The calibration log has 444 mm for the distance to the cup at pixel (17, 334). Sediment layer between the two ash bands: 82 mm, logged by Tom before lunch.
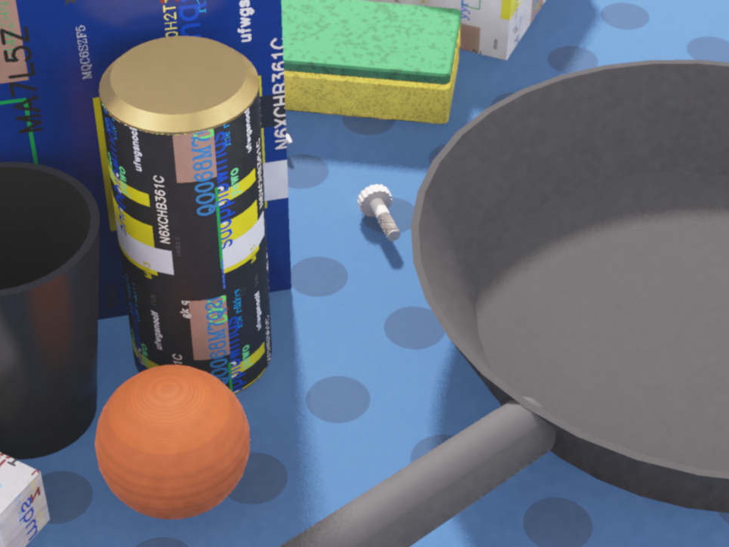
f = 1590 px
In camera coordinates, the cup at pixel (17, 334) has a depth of 444 mm.
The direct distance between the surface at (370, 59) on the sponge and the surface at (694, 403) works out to 189 mm.
